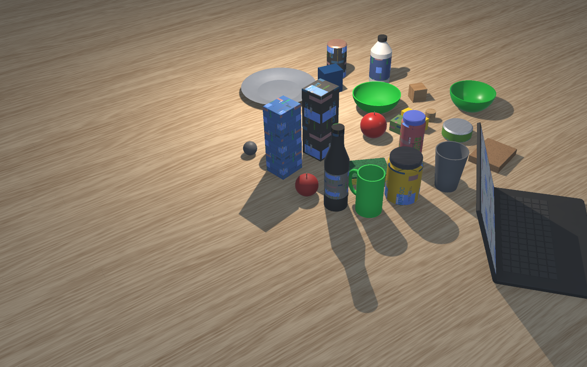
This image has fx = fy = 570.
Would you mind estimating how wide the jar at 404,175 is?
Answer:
About 8 centimetres.
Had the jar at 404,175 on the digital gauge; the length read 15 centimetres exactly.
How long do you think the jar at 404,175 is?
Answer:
15 centimetres.
